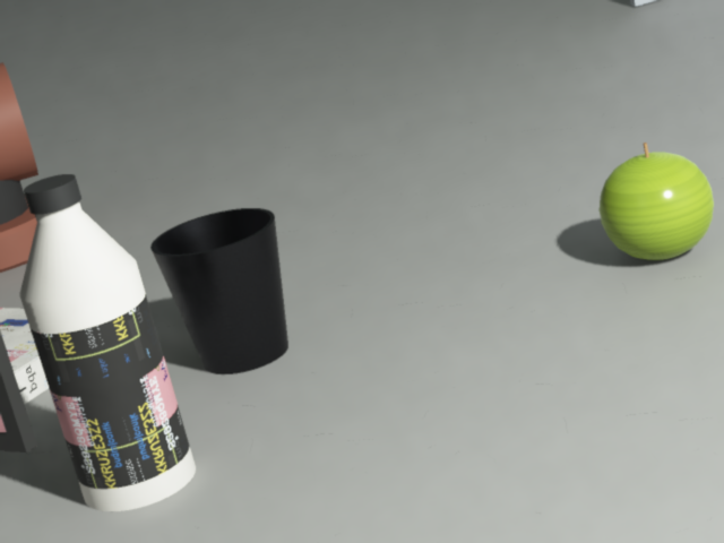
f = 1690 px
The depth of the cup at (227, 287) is 1.111 metres.
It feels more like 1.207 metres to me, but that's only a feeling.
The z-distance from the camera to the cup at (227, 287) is 1.111 metres.
